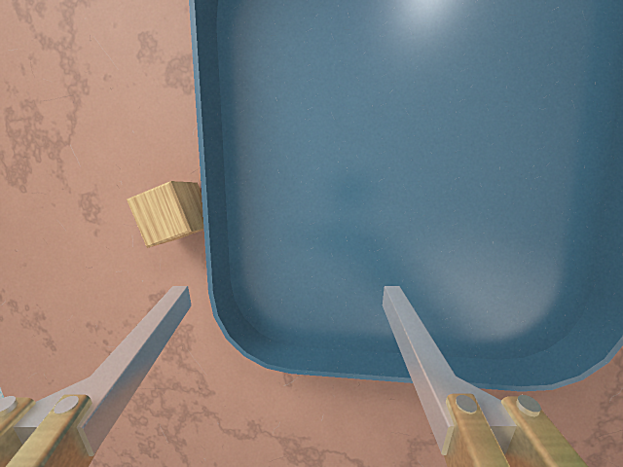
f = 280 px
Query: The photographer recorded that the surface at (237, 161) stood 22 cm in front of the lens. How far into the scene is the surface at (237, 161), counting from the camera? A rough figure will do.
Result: It's 22 cm away.
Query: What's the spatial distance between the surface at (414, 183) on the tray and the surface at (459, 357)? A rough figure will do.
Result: I get 14 cm.
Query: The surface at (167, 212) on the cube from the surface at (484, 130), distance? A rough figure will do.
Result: Straight line: 23 cm.
